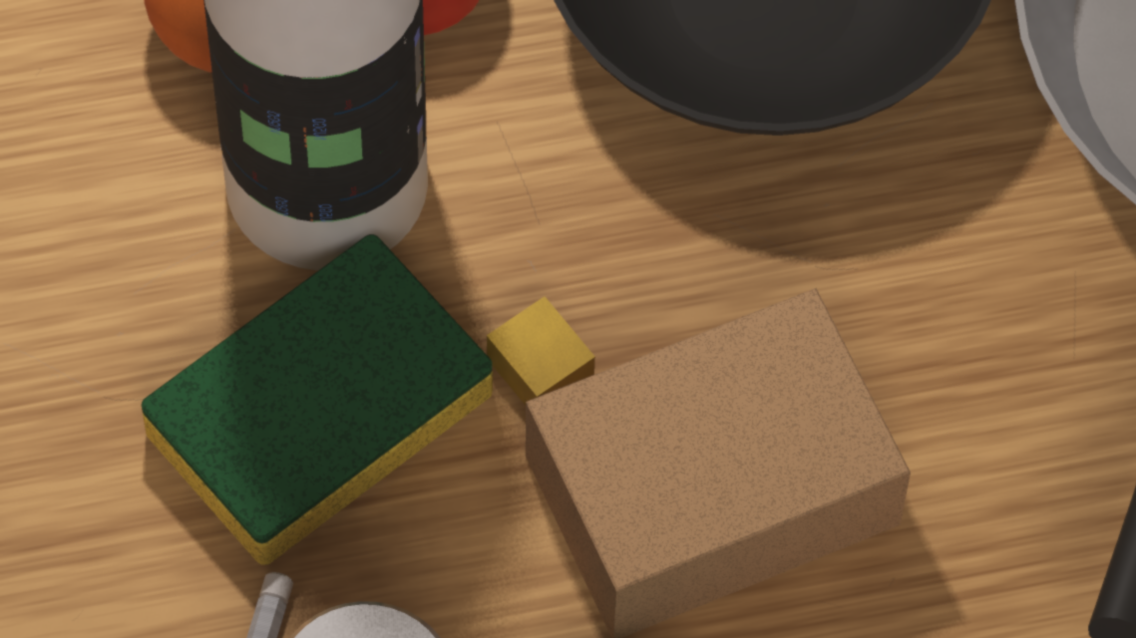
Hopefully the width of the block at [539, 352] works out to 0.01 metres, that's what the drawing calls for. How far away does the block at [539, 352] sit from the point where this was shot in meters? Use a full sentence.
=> Along the camera's viewing axis, the block at [539, 352] is 1.71 metres out.
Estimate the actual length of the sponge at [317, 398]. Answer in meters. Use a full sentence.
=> The span of the sponge at [317, 398] along its longest direction is 0.11 metres.
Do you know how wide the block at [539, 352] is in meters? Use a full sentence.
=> The width across the block at [539, 352] works out to 0.03 metres.
